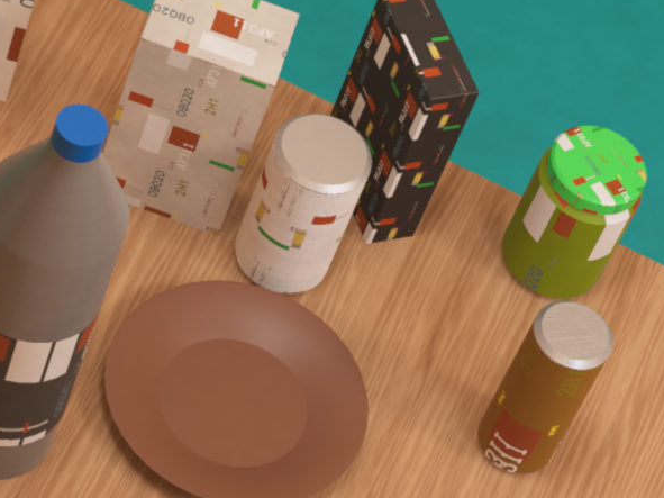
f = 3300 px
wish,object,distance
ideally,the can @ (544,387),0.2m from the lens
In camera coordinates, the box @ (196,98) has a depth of 2.1m.
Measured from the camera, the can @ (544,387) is 2.1m away.
